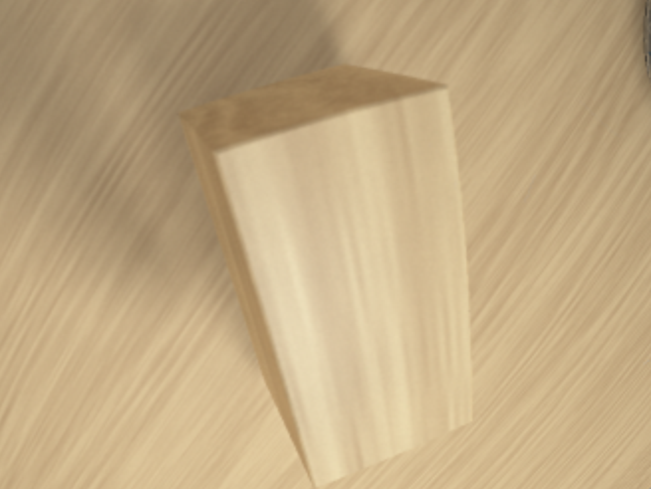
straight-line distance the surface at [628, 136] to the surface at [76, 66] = 16.4 cm
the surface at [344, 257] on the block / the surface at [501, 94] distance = 8.1 cm
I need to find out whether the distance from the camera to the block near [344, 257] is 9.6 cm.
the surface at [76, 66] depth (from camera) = 10.7 cm
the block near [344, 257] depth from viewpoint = 9.5 cm
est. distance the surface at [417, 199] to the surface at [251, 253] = 3 cm
